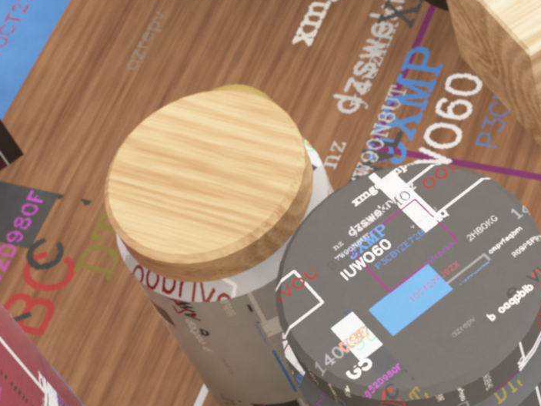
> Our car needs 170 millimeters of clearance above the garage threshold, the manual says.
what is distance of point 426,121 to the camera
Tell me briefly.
Approximately 587 millimeters.
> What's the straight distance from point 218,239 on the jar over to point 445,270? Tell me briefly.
Around 91 millimeters.
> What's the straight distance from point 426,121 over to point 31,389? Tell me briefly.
I get 223 millimeters.
